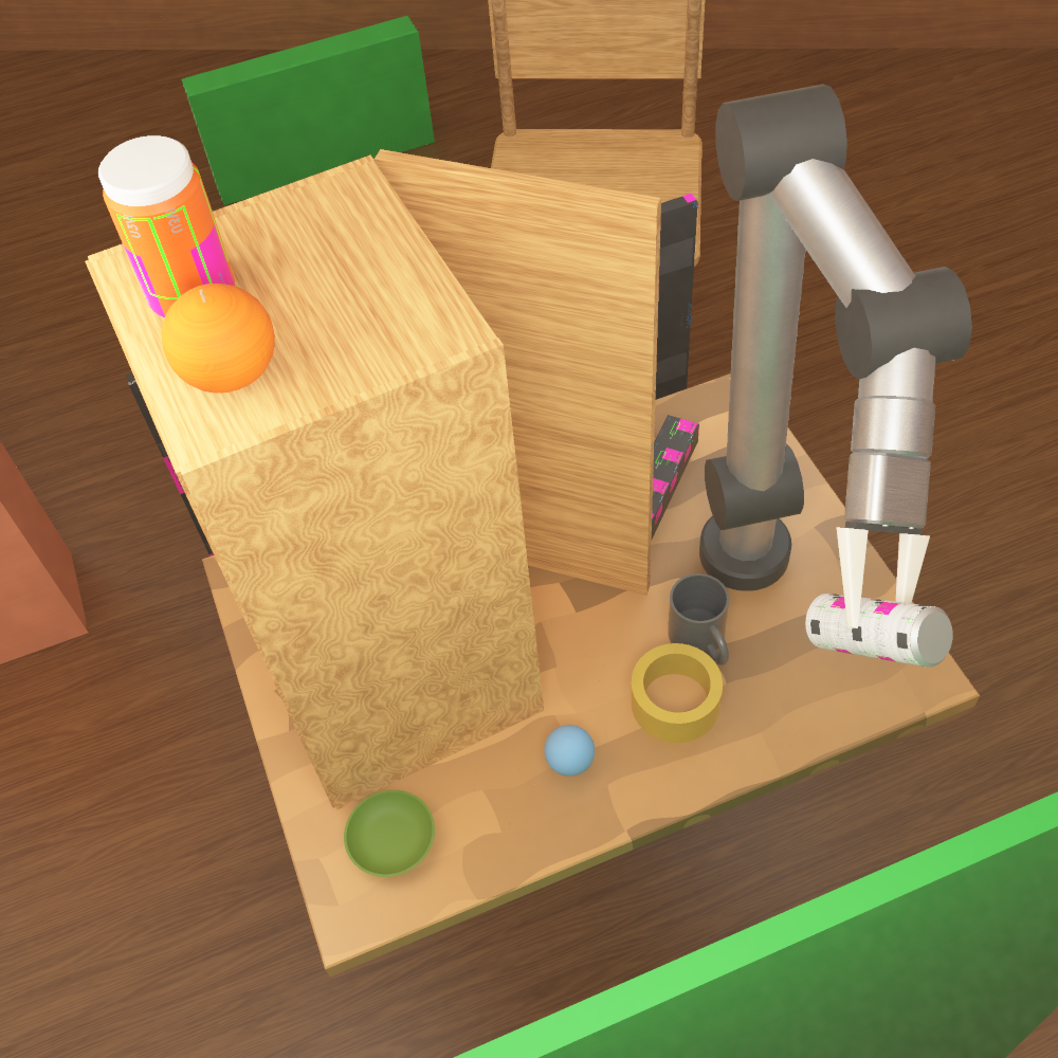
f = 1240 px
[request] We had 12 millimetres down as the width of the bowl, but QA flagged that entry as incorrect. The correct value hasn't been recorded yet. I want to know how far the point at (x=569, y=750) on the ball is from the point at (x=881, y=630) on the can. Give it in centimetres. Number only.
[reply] 40.9
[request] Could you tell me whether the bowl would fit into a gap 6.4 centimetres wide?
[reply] No
